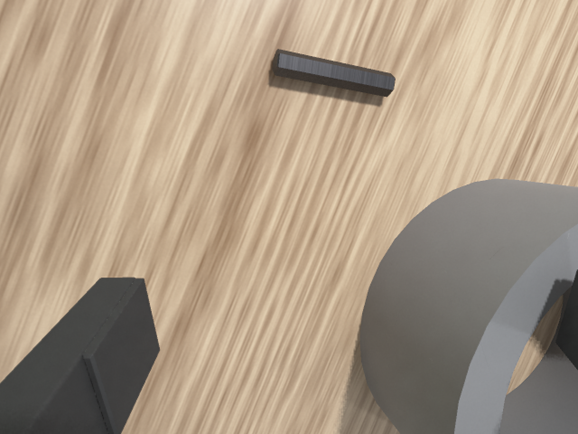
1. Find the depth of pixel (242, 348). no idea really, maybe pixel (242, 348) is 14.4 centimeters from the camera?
Approximately 12.2 centimeters.
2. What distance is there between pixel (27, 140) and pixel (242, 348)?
Approximately 7.8 centimeters.
